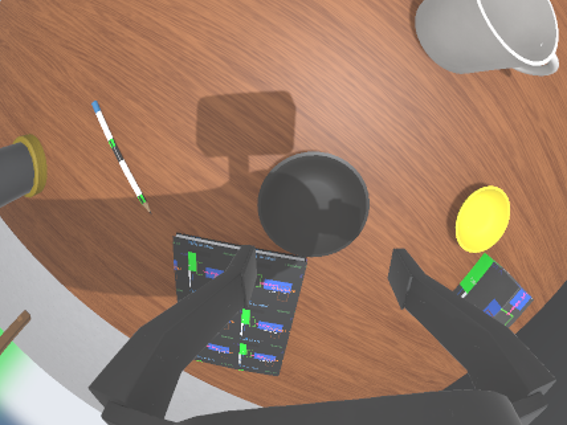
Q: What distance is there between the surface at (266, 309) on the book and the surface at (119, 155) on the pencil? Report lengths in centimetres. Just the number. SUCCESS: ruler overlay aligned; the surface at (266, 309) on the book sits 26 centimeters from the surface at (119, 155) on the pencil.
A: 26
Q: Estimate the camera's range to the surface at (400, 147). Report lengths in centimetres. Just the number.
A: 24.7
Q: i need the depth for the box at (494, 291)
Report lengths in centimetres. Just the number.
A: 23.6
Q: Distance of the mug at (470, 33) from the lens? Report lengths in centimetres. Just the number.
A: 12.8
